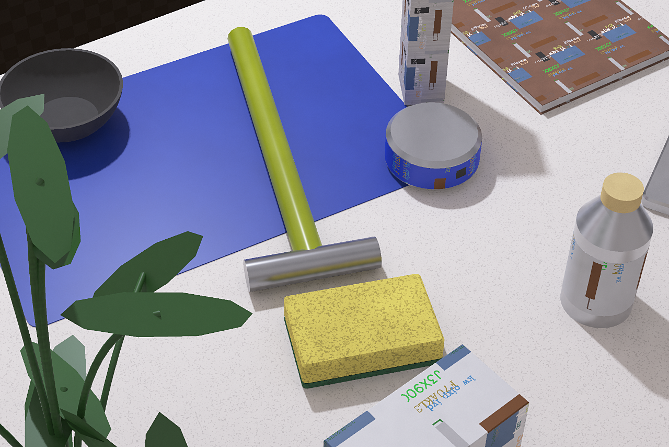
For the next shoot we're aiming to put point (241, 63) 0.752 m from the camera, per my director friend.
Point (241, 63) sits 1.216 m from the camera.
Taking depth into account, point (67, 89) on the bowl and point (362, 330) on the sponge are 0.408 m apart.
